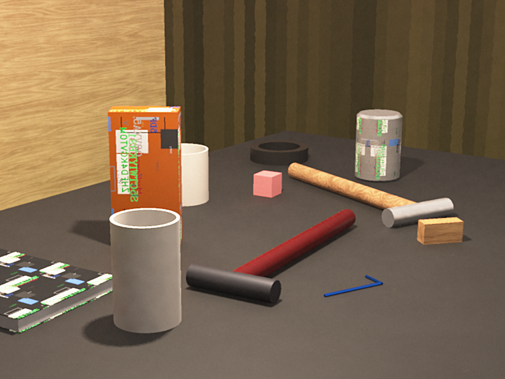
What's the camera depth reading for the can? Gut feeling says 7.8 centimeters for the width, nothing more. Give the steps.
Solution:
Physical size ≈ 7.2 cm
Edges: (356, 145), (400, 147)
Size in the image = √((400 − 356)² + (147 − 145)²) = 44 px
Focal length ≈ 970 px
Distance = focal length × physical size / size in the image = 970 × 7.2 / 44 = 158.7 cm
